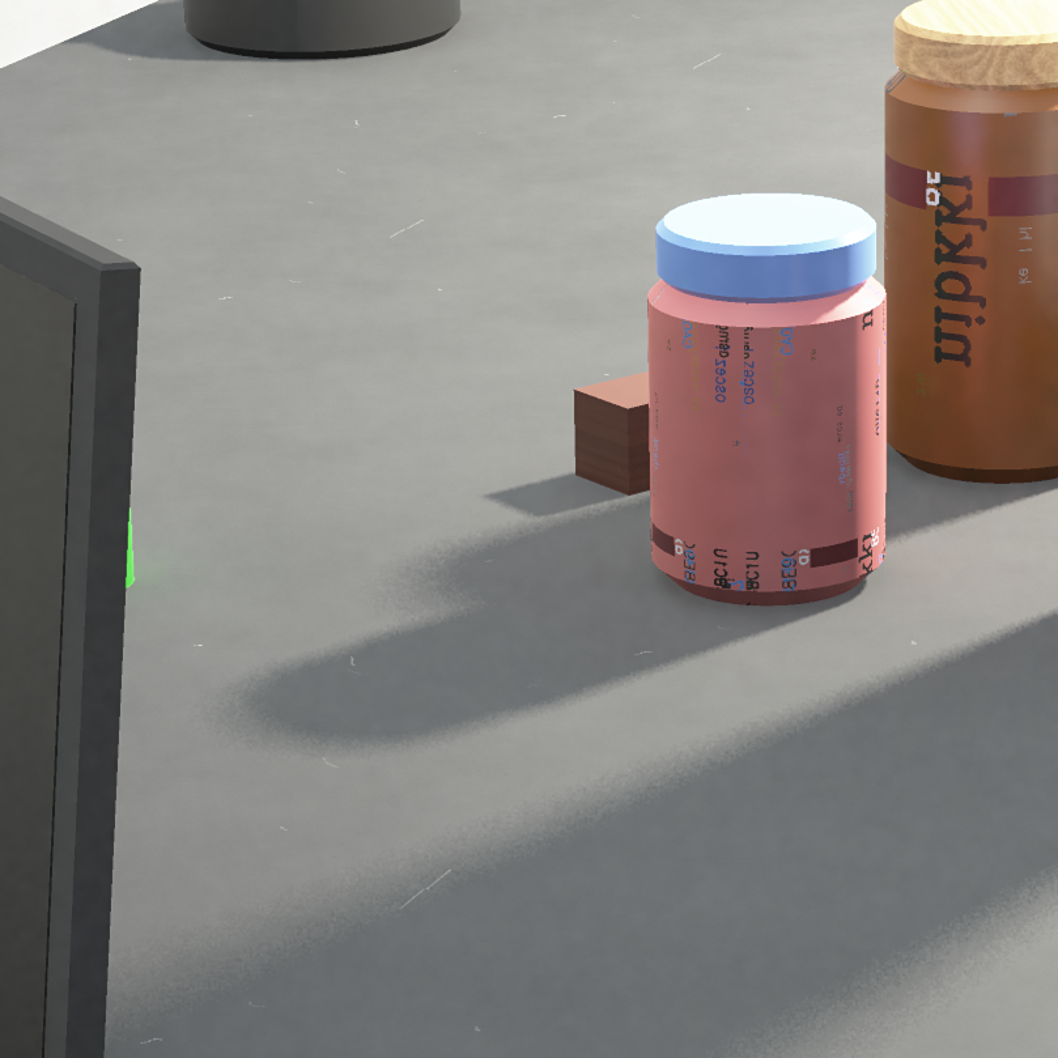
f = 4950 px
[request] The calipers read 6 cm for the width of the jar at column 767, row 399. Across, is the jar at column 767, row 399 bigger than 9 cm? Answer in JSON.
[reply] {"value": false}
